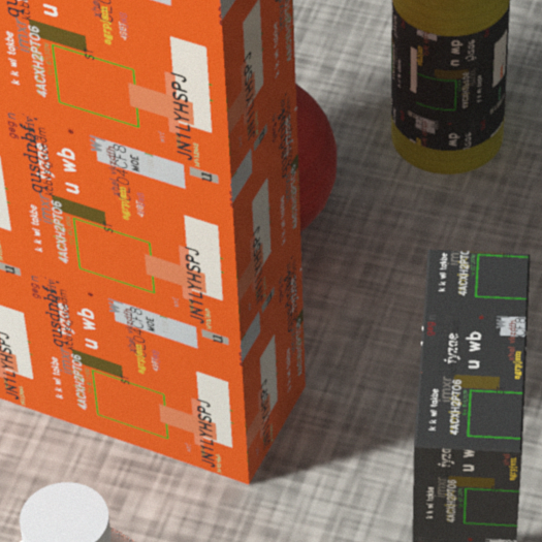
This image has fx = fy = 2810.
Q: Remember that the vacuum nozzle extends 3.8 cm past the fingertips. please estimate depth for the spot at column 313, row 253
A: 120.6 cm
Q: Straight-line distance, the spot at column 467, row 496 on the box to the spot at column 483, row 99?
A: 32.1 cm
